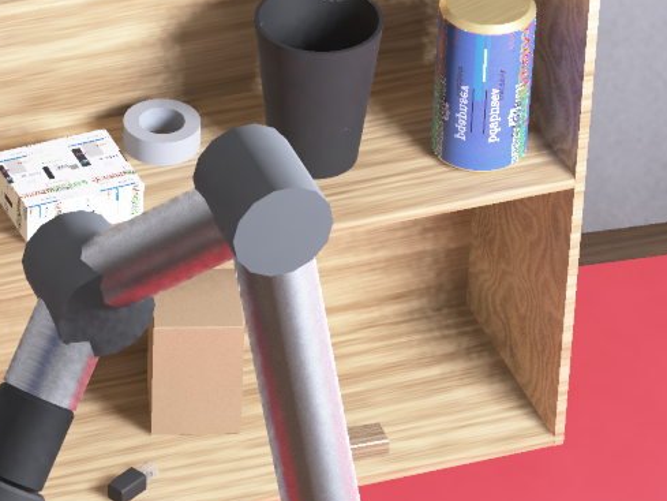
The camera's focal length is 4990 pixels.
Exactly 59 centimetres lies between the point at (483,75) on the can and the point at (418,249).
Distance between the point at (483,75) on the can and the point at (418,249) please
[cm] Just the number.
59
